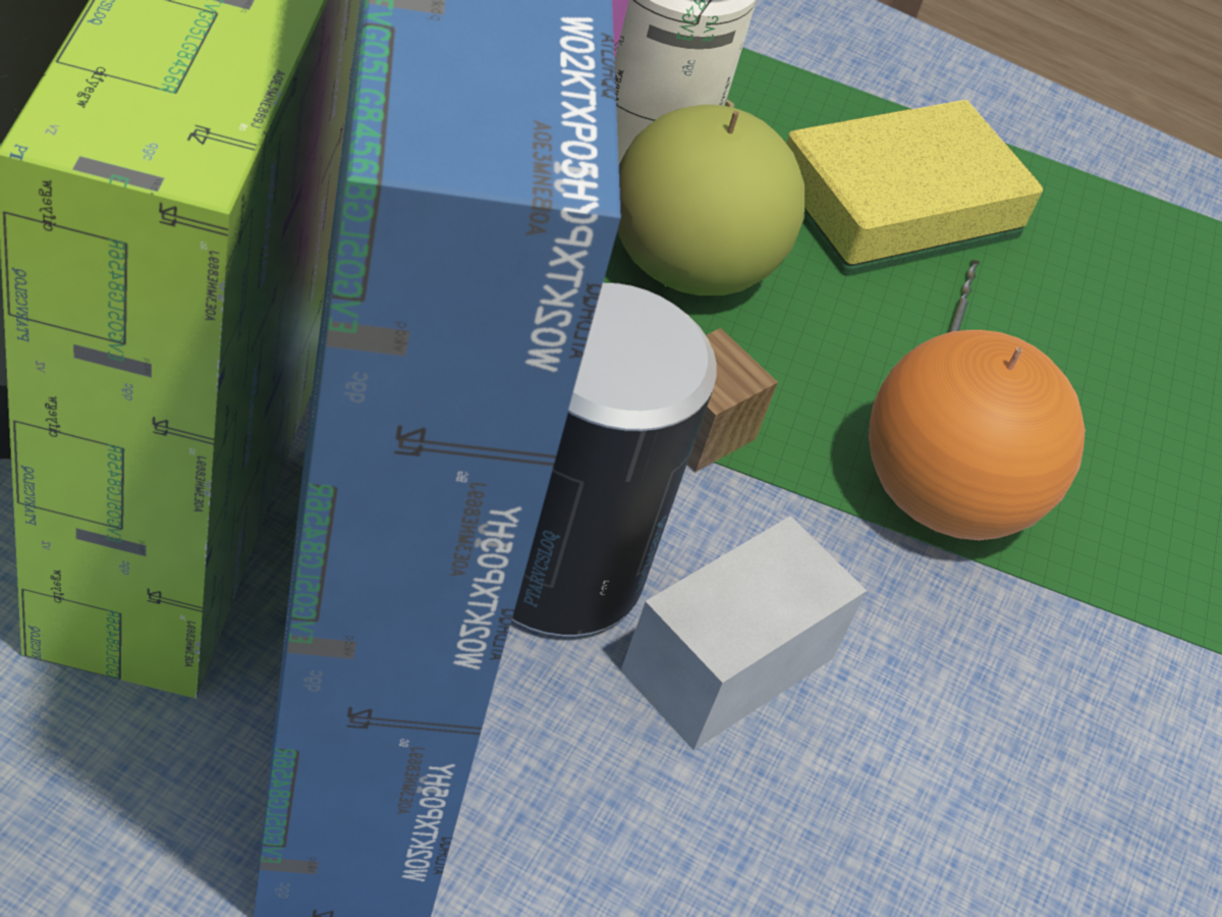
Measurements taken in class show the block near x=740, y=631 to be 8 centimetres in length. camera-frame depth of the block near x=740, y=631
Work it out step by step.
Physical size = 8.0 cm (given)
Opposite edges: (642, 693), (838, 564)
Apparent size = √((838 − 642)² + (693 − 564)²) = 235 px
Focal length ≈ 1910 px
Distance = focal length × physical size ÷ apparent size = 1910 × 8.0 ÷ 235 = 65.0 cm
